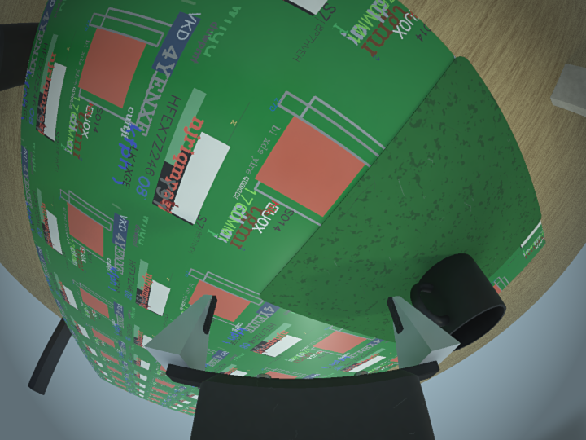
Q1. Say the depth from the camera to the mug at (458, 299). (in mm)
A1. 167 mm

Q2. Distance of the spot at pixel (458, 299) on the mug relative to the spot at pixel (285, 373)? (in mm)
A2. 333 mm

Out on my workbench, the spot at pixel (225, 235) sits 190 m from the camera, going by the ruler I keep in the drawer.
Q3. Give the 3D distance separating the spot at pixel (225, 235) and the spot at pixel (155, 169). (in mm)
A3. 80 mm

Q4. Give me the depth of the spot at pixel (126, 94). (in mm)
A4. 122 mm

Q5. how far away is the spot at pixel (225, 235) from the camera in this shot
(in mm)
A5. I think there's been a mix-up: it looks like 190 mm, not 190 m.

